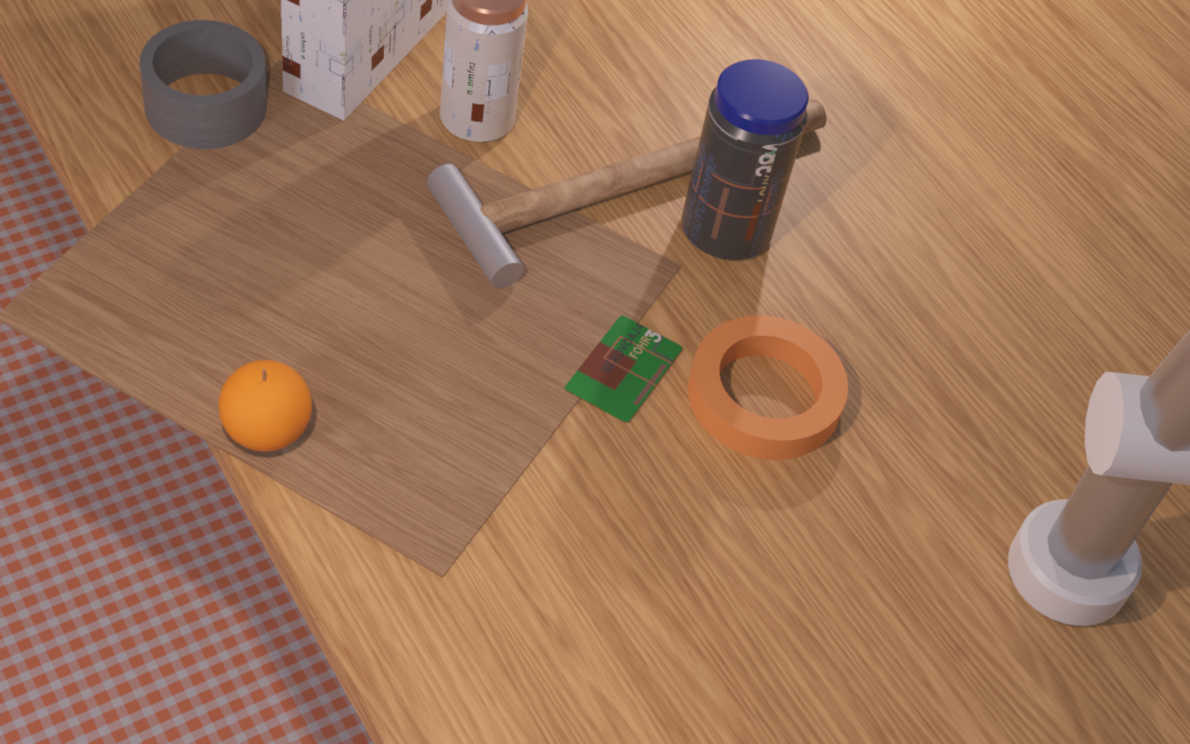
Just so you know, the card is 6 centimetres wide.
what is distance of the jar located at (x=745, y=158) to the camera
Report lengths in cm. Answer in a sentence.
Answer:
That's 144 centimetres.
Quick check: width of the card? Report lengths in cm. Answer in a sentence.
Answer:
That's given as 6 centimetres.
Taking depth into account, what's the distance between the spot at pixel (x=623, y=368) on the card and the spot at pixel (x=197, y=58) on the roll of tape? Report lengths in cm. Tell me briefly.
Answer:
Straight line: 49 centimetres.
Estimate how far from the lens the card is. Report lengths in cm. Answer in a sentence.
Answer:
It's 145 centimetres away.
